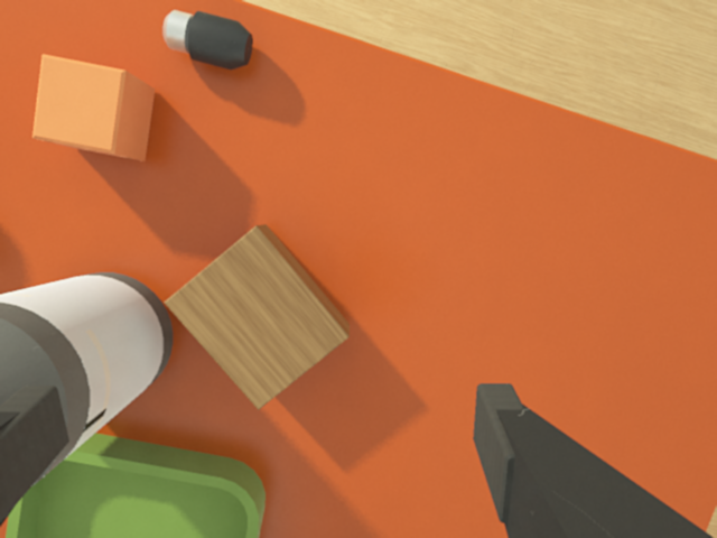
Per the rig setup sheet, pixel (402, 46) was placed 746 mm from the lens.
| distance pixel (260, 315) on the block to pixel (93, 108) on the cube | 86 mm |
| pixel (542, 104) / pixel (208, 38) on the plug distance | 122 mm |
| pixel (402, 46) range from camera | 746 mm |
